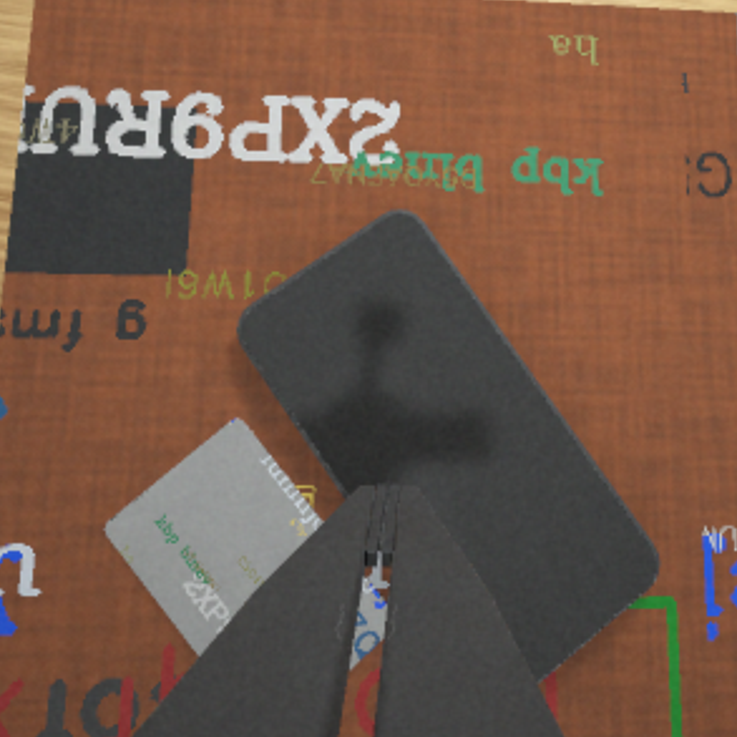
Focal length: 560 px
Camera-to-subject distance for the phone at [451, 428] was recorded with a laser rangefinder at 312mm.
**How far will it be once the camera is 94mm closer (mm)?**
218

